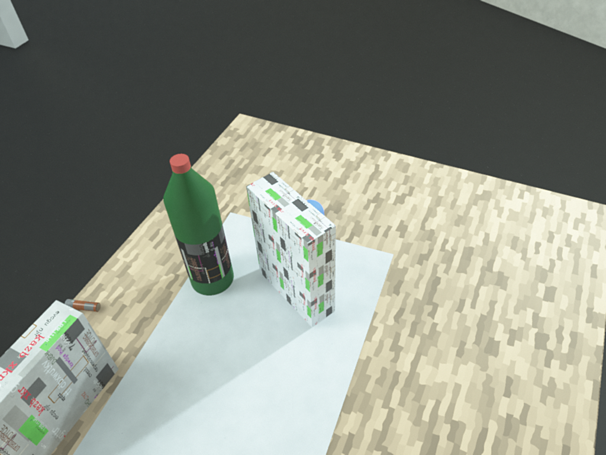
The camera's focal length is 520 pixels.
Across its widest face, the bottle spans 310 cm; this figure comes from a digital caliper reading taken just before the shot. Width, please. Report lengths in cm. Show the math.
310 cm can't be right, so I'll go by the picture.
Distance ≈ 89.8 cm
Opposite edges: (174, 232), (220, 216)
Apparent size = √((220 − 174)² + (232 − 216)²) = 49 px
True size = distance × apparent size / focal length = 89.8 × 49 / 520 = 8.5 cm
